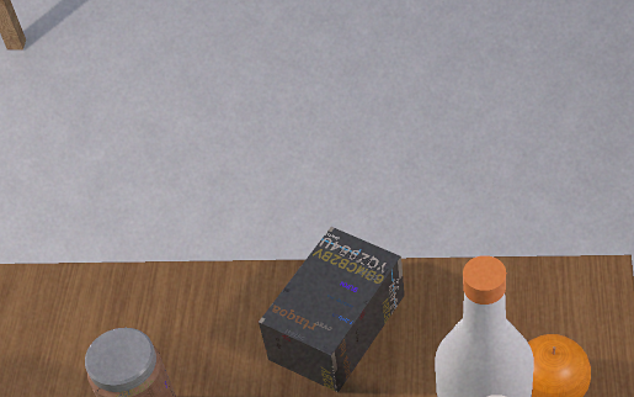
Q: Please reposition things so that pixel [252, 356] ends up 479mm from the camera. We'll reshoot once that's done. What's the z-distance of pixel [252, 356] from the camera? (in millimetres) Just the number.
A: 1171
